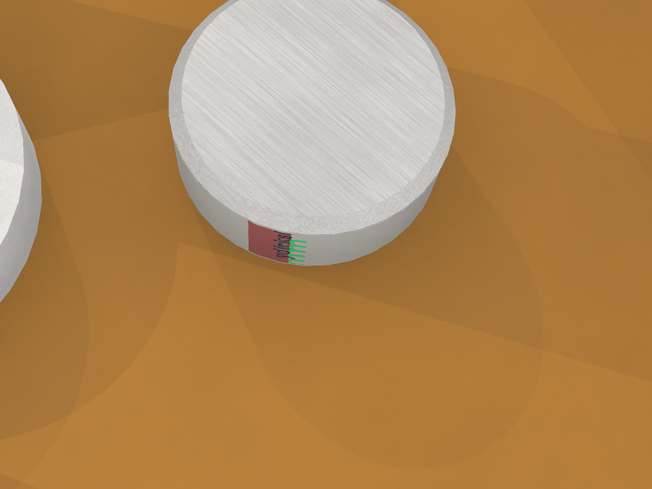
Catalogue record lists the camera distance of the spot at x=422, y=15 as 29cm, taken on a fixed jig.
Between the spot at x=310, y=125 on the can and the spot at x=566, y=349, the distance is 9cm.
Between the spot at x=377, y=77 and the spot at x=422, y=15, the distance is 5cm.
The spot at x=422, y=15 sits 29cm from the camera.
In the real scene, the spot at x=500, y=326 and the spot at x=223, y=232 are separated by 8cm, point to point.
